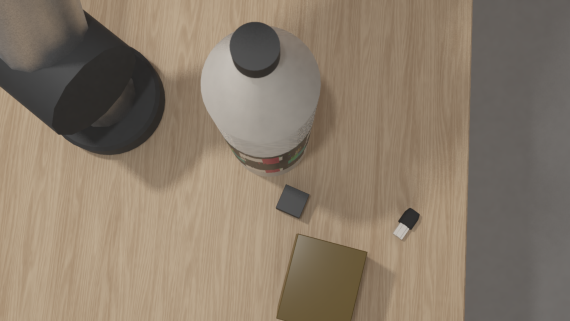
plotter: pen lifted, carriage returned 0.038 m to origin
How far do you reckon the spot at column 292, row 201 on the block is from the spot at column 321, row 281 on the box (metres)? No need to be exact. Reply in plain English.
The segment joining the spot at column 292, row 201 on the block and the spot at column 321, row 281 on the box has a length of 0.11 m.

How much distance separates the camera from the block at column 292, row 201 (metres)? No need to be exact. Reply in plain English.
The depth of the block at column 292, row 201 is 0.59 m.

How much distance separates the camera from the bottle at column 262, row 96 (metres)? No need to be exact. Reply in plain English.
The camera sees the bottle at column 262, row 96 at a depth of 0.36 m.

